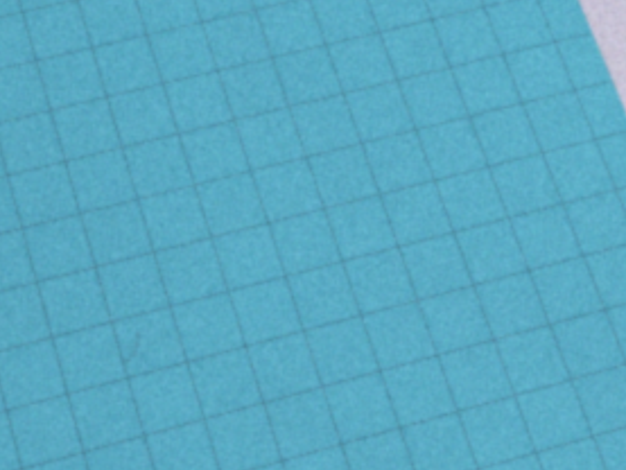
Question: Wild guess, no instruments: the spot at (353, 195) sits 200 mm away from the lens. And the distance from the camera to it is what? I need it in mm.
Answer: 280 mm, roughly.

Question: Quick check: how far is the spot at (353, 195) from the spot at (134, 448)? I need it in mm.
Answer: 66 mm

